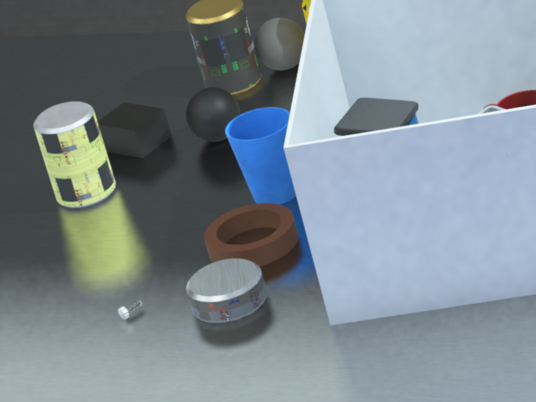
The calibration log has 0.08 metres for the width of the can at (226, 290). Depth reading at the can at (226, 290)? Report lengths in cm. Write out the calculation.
Actual size: about 8.0 cm, as given
Edge pixels: (189, 301), (263, 280)
Apparent size = sqrt((263 - 189)^2 + (301 - 280)^2) = 77 px
Focal length: about 2760 px
Depth = focal length * actual size / apparent size = 2760 * 8.0 / 77 = 286.8 cm
